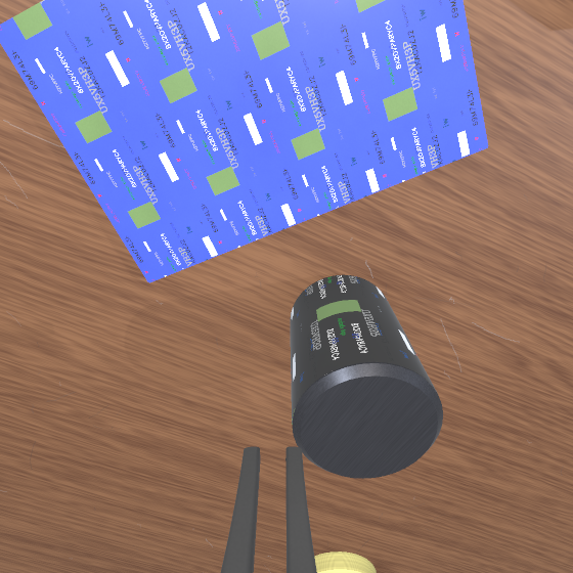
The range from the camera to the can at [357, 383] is 17 centimetres.
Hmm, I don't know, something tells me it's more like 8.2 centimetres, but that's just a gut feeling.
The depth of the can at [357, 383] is 17 centimetres.
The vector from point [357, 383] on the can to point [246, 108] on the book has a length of 15.8 centimetres.
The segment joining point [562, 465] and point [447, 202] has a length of 28.4 centimetres.
